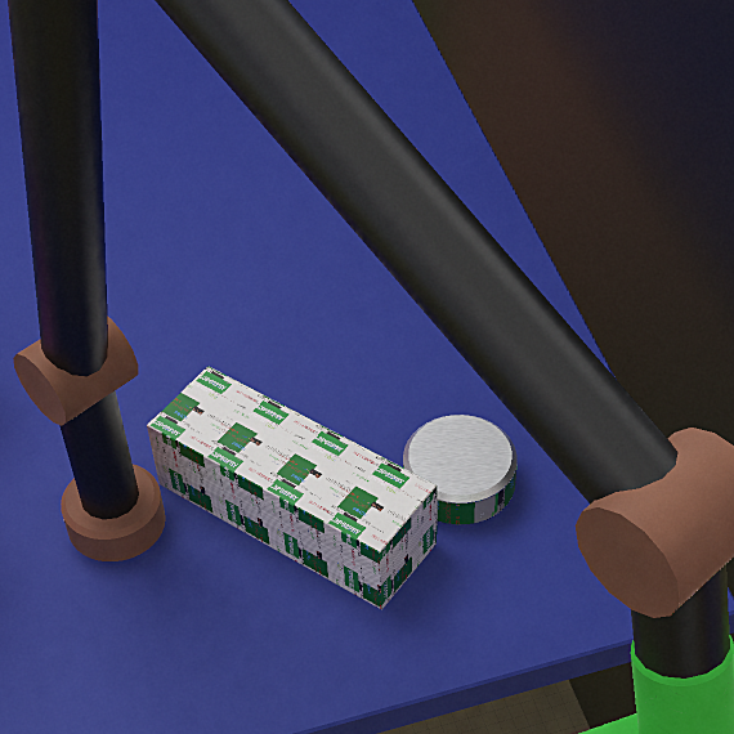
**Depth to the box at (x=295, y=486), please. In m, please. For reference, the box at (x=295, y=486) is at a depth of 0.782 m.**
0.782 m

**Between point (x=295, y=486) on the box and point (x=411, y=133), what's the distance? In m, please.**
0.35 m

